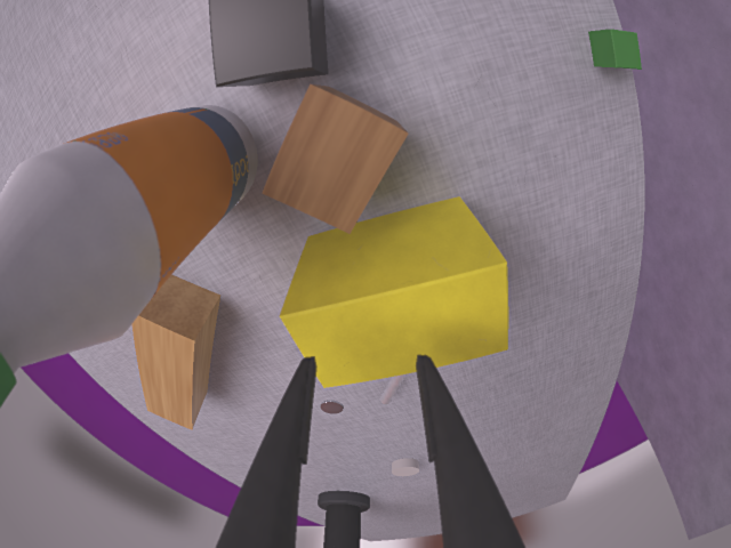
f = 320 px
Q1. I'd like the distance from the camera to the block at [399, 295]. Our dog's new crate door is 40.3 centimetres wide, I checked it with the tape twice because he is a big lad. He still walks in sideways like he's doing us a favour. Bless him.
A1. Roughly 11.4 centimetres.

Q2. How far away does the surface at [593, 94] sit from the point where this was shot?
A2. Roughly 12.8 centimetres.

